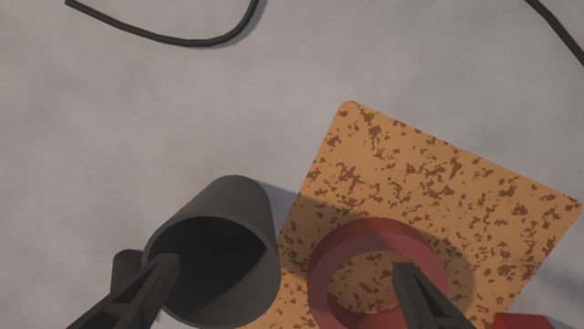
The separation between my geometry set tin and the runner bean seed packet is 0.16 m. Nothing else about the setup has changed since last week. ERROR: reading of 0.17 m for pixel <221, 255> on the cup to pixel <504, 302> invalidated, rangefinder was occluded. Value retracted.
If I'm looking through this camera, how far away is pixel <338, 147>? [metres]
0.268 m
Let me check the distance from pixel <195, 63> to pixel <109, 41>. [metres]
0.058 m
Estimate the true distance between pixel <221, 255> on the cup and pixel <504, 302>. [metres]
0.236 m
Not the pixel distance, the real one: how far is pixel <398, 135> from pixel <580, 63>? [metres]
0.127 m
